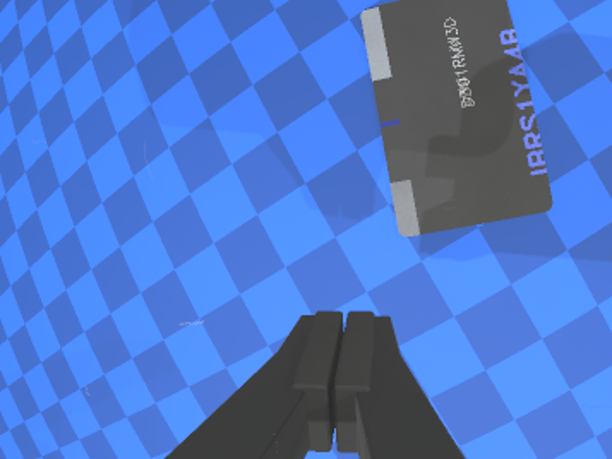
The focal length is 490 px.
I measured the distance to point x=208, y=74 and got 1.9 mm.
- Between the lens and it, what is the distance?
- About 192 mm, going by the photo. Is 1.9 mm a typo?
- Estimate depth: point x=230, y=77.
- Roughly 188 mm.
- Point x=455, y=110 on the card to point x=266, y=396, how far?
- Roughly 118 mm.
